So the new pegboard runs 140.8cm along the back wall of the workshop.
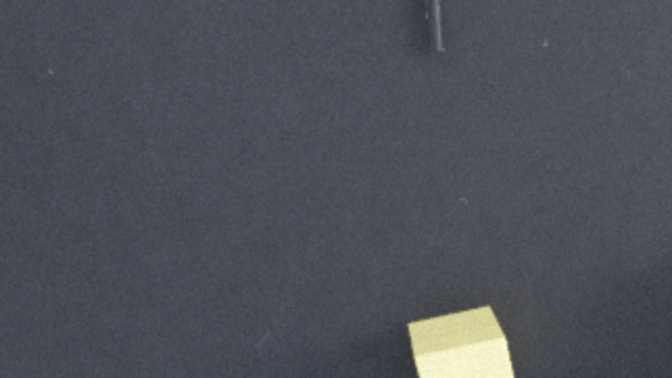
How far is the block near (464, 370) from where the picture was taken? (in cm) 22.8
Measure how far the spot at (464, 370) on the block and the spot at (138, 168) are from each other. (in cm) 12.1
